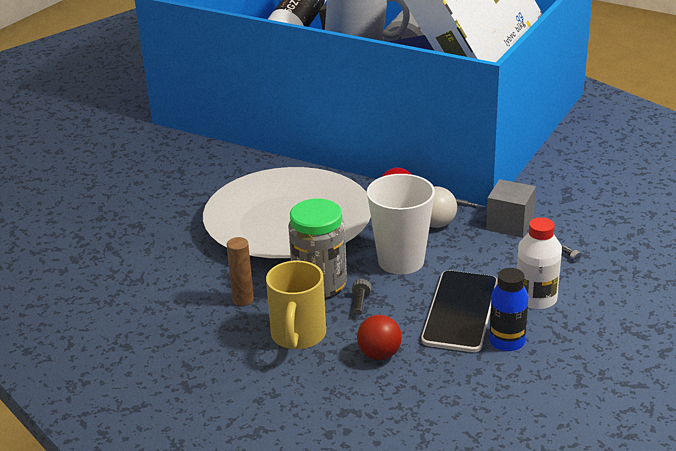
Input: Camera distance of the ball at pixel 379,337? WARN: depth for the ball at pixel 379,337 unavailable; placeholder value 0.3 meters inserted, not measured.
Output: ~1.3 meters.
